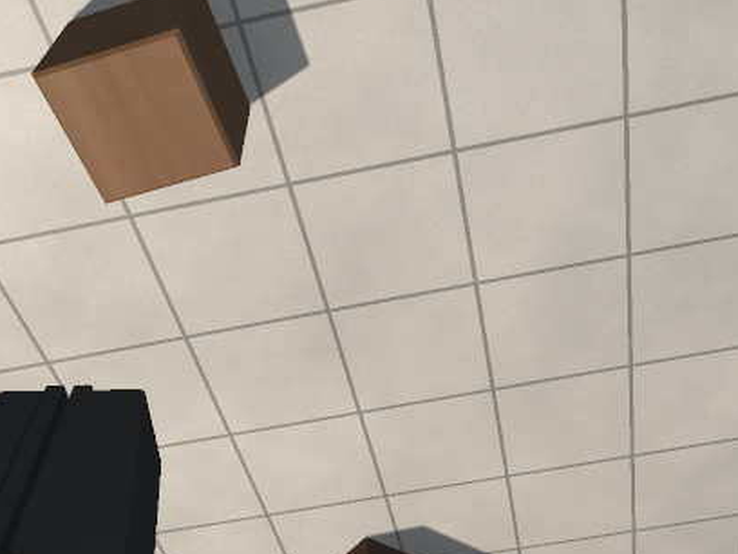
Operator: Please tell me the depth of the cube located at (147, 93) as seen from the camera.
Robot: around 0.138 m
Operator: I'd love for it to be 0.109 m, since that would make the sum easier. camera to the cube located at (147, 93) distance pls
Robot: around 0.138 m
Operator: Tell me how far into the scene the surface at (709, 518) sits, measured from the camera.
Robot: around 0.257 m
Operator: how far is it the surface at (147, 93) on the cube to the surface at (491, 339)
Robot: around 0.109 m
